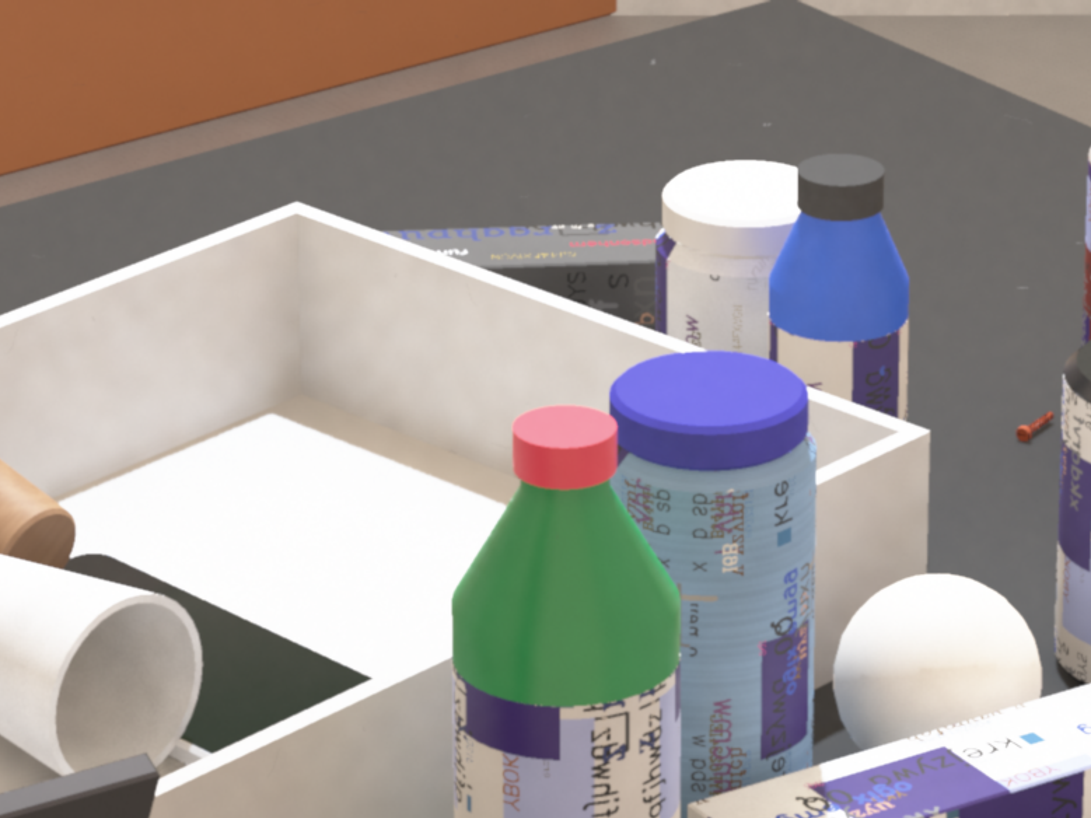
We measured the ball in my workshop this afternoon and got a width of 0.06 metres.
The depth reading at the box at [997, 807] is 1.69 metres.
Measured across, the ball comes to 0.06 metres.
